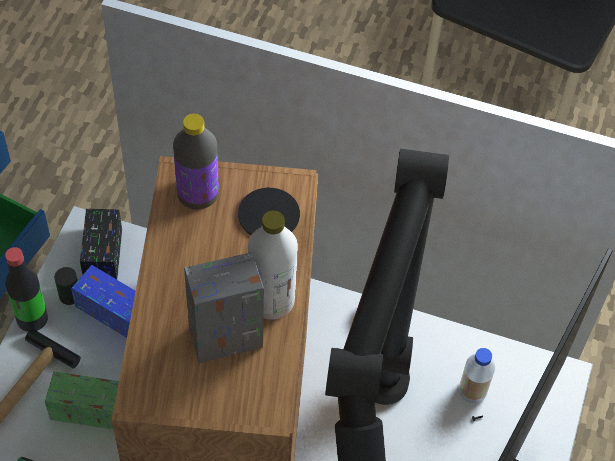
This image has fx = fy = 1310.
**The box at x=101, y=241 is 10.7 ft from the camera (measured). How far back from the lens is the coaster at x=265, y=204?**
The depth is 8.5 ft.

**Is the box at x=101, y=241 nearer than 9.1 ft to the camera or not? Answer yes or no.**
No

